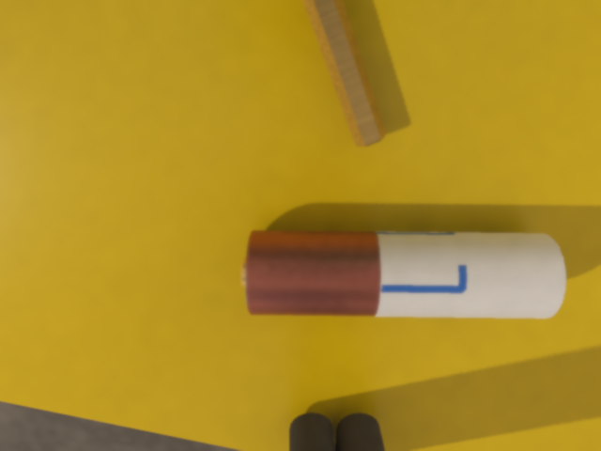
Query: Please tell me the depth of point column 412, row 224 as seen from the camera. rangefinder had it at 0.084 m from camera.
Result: 0.084 m.
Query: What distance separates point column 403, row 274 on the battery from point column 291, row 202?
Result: It comes to 0.023 m.
